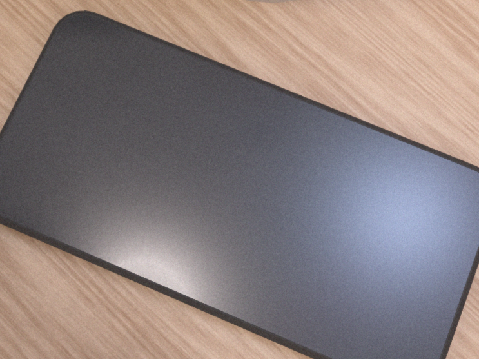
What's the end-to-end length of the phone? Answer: around 140 millimeters
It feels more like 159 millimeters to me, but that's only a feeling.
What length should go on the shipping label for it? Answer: around 140 millimeters
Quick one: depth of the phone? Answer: around 244 millimeters
